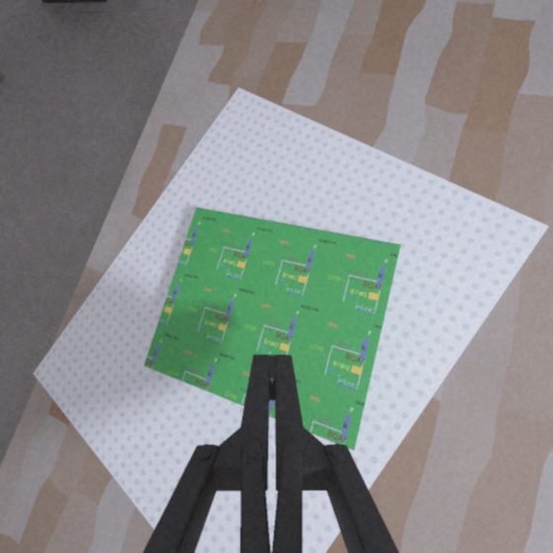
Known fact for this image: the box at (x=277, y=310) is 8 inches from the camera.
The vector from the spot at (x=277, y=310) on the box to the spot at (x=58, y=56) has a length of 83 inches.
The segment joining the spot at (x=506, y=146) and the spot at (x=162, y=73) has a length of 59 inches.
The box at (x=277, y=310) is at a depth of 8 inches.
